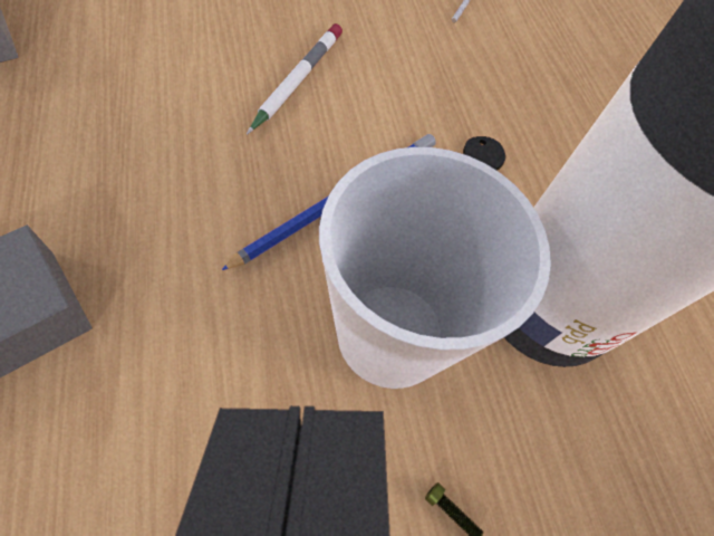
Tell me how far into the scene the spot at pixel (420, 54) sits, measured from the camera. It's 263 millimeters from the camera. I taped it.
That's 263 millimeters.
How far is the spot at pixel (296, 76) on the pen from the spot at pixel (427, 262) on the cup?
It comes to 123 millimeters.
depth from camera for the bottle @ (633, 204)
Depth: 115 millimeters.
